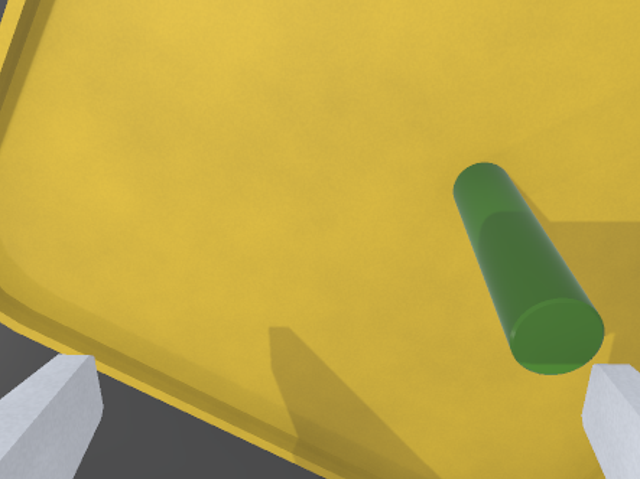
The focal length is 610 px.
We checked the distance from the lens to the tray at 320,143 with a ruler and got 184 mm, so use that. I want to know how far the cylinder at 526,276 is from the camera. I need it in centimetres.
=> 12.1
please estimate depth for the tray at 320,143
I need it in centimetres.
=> 18.4
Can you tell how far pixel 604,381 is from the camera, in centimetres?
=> 11.2
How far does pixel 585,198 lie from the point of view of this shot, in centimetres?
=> 18.6
